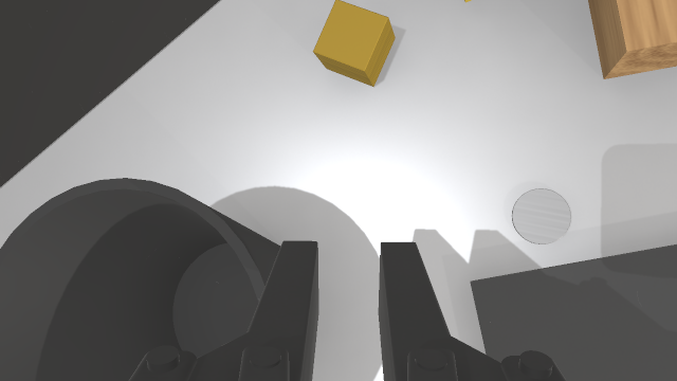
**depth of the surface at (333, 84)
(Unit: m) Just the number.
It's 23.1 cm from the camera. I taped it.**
0.231

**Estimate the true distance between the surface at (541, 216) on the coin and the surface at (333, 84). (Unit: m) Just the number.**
0.097

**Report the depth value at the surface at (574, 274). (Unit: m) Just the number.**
0.198

